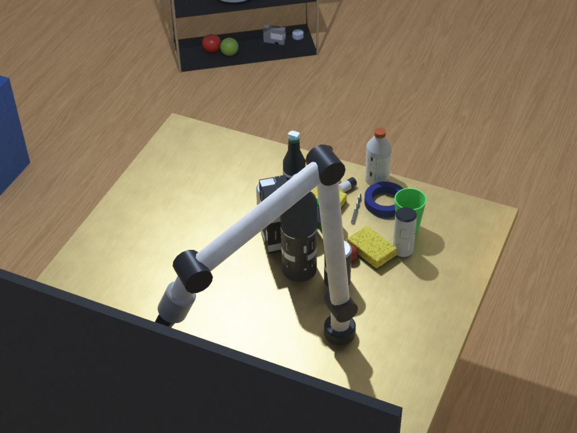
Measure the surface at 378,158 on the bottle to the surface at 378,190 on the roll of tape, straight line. 0.1 m
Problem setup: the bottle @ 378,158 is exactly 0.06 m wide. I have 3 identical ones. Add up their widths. 0.18 m
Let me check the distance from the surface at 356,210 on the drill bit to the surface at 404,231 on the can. 0.2 m
